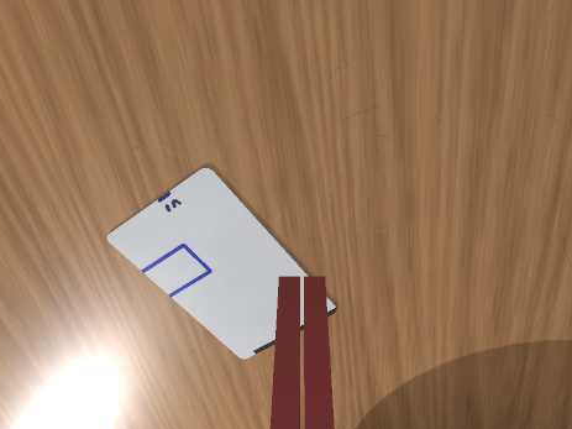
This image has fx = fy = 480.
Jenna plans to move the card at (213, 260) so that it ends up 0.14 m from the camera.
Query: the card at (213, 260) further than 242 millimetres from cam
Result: No.
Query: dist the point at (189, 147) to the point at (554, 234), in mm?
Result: 143 millimetres.
